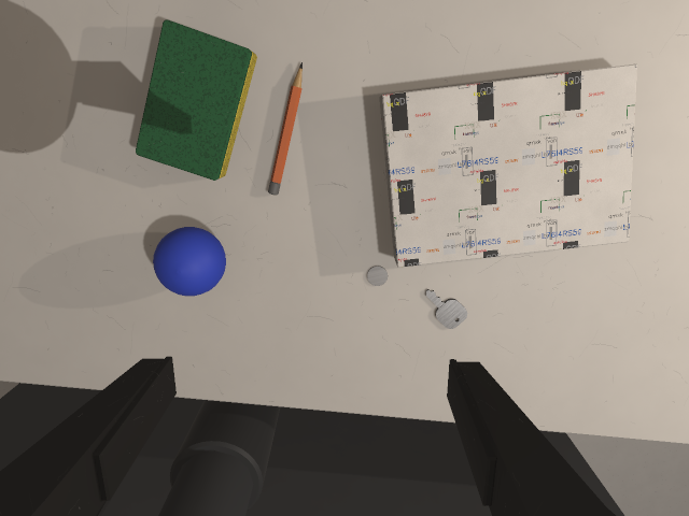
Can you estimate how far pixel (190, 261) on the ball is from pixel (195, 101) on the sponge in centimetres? 12 cm.
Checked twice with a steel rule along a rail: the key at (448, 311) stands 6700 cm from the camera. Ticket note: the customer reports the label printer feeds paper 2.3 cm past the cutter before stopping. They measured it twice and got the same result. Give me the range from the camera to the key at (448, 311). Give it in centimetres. That 6700 cm doesn't fit this picture. I'd estimate 43.2 cm.
